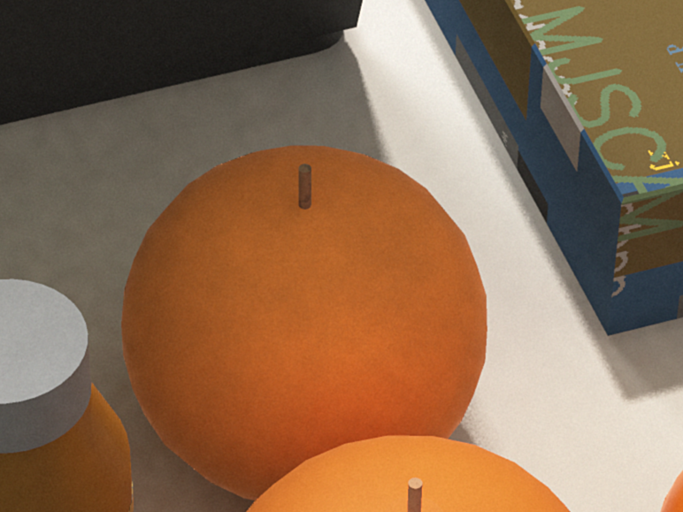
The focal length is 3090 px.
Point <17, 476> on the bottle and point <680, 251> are 187 mm apart.
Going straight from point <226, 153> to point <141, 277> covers 107 mm.
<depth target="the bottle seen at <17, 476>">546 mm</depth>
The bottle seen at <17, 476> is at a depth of 546 mm.
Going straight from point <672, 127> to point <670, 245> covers 26 mm.
